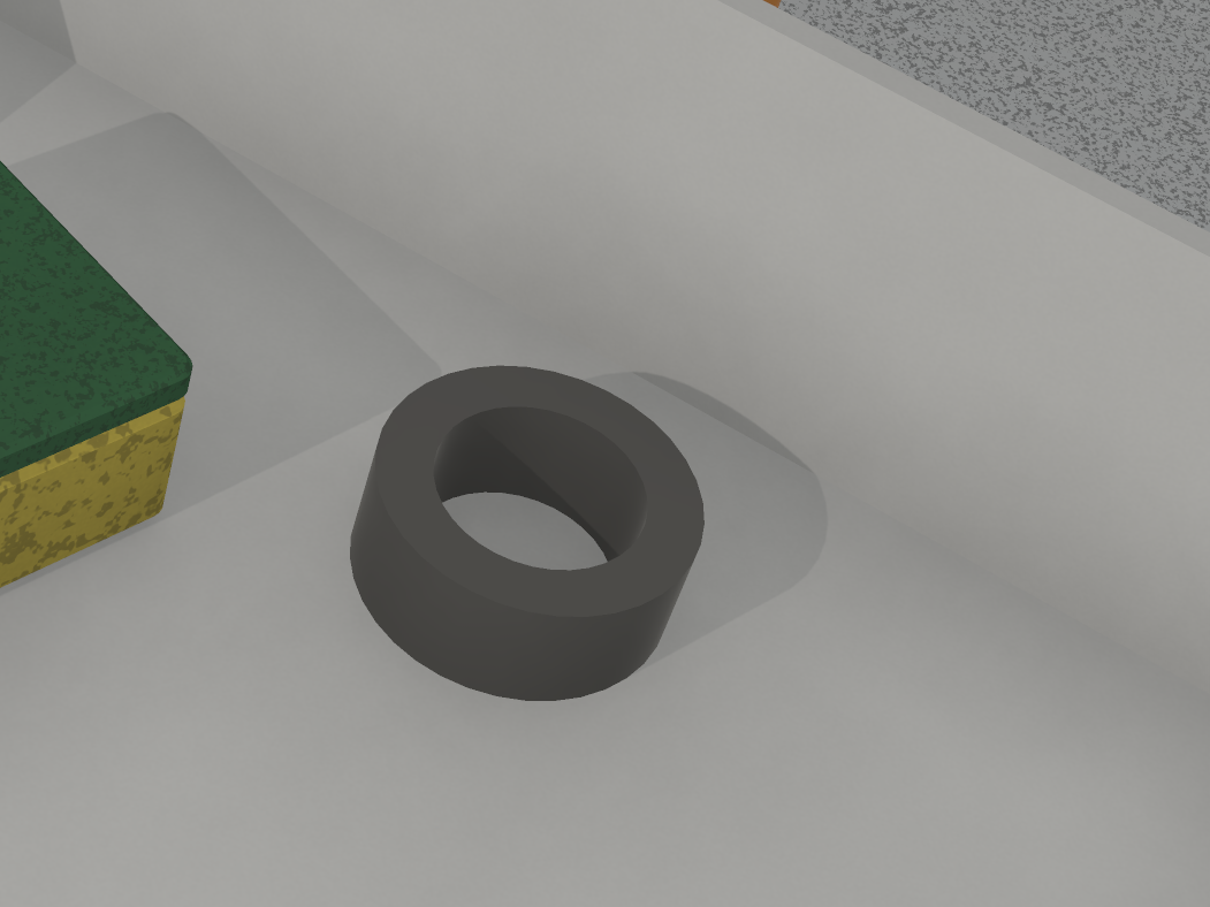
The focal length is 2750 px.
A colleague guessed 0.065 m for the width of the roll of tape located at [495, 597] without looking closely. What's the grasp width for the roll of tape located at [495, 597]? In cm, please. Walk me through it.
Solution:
Distance from the camera: about 39.2 cm
Edge pixels: (365, 486), (684, 581)
Size in pixels = sqrt((684 - 365)^2 + (581 - 486)^2) = 333 px
Actual size = distance from the camera * size in pixels / focal length = 39.2 * 333 / 2750 = 4.7 cm
